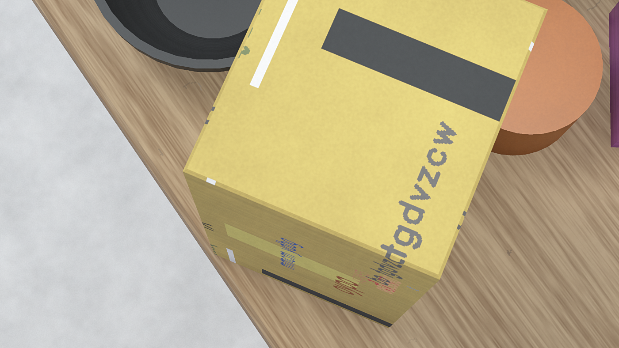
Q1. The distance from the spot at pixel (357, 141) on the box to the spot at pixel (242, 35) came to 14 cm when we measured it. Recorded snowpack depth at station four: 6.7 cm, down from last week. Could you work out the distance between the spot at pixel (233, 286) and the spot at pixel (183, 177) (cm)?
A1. 4 centimetres.

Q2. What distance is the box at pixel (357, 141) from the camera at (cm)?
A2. 25.7 centimetres.

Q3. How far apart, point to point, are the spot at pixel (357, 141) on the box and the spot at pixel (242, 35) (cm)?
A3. 14 centimetres.

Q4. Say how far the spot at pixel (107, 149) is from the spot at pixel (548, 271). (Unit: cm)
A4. 83.9 centimetres.

